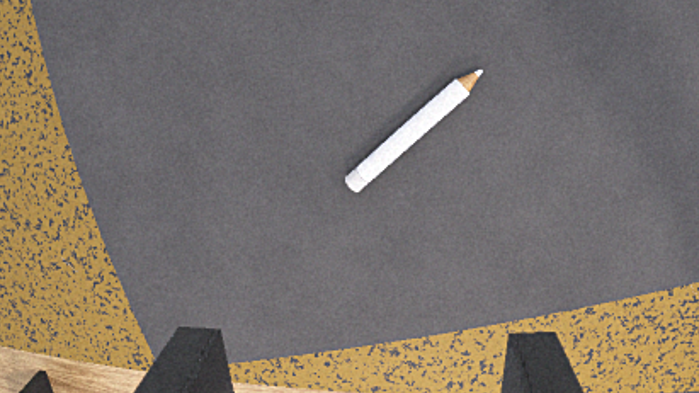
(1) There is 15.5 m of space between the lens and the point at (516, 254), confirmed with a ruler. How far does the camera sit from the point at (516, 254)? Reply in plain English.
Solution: 15.5 m can't be right. It looks like about 15.5 inches.
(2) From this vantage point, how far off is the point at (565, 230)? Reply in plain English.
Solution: Around 15 inches.
